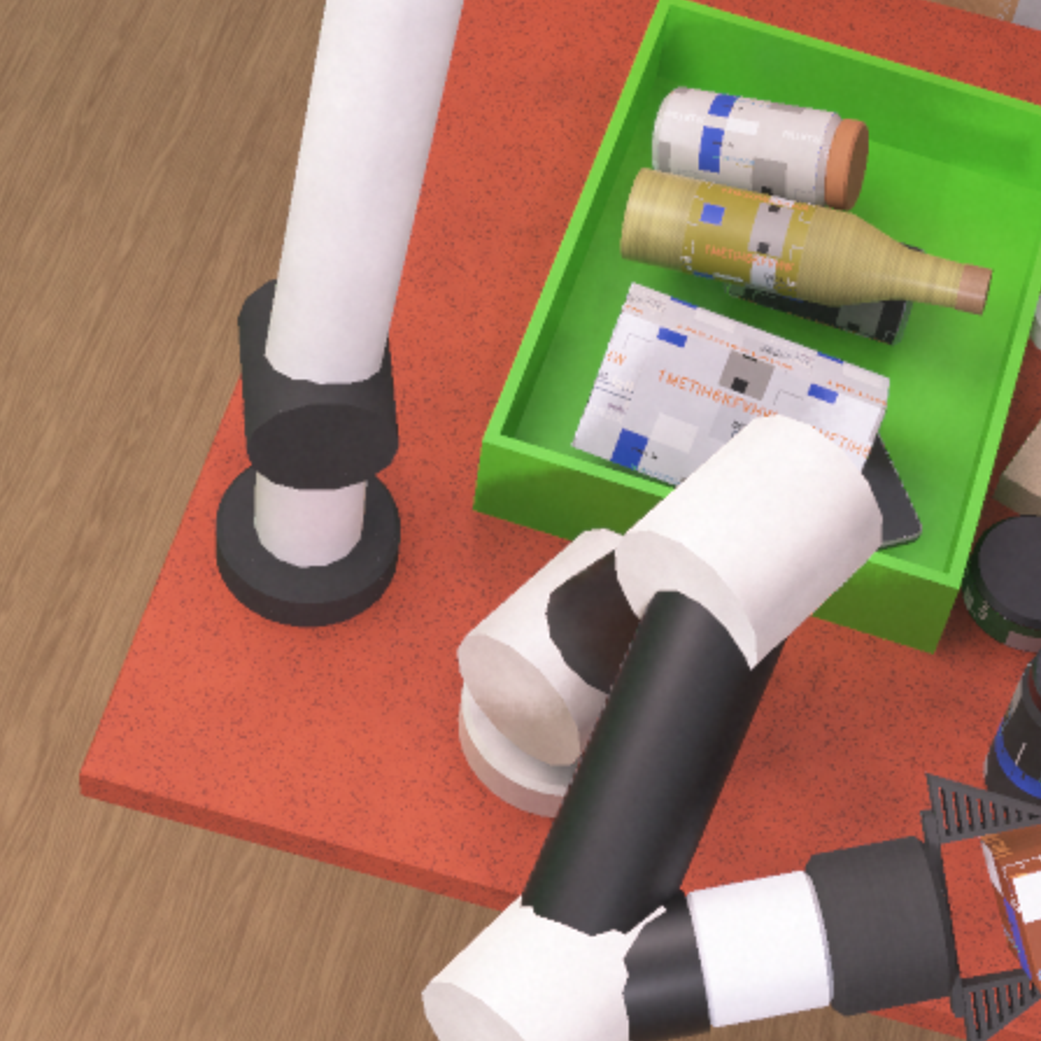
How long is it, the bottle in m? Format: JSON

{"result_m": 0.23}

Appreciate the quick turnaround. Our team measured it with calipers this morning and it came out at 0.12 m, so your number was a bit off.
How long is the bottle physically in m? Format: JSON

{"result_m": 0.12}

